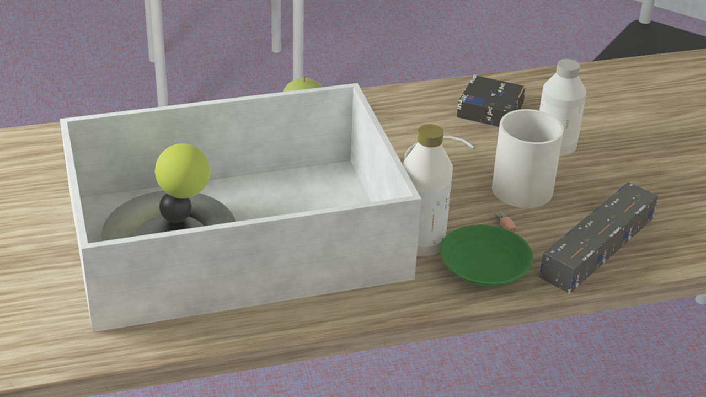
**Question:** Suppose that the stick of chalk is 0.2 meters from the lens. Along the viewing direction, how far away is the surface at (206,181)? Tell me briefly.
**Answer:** The surface at (206,181) sits 1.44 meters from the camera.

